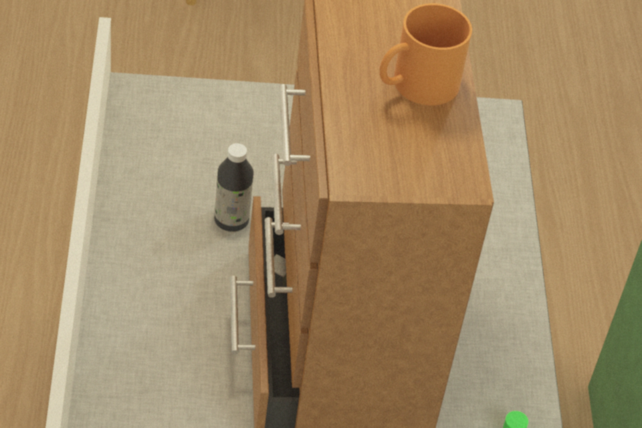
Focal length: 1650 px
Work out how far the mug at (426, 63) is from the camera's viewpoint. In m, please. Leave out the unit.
2.13
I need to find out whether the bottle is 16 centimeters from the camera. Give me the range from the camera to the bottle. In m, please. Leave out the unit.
2.67
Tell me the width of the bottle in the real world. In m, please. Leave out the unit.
0.06
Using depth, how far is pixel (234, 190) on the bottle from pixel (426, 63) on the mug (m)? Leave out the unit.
0.63
